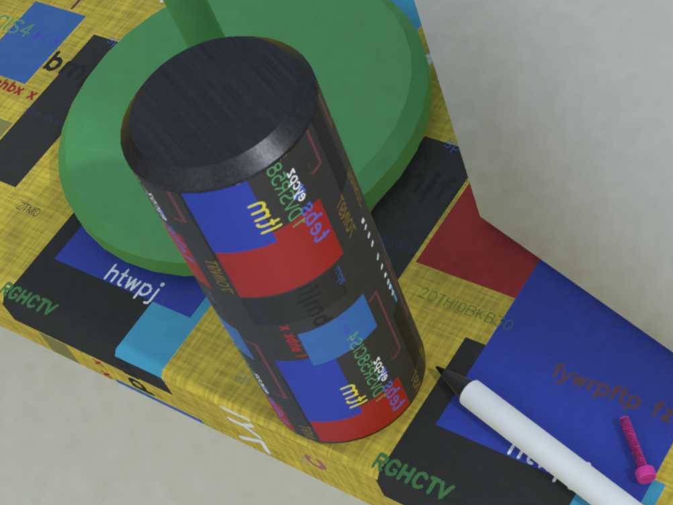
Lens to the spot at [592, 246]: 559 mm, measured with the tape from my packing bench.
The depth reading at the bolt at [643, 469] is 536 mm.
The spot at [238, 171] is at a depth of 451 mm.
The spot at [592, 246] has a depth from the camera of 559 mm.
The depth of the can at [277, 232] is 475 mm.
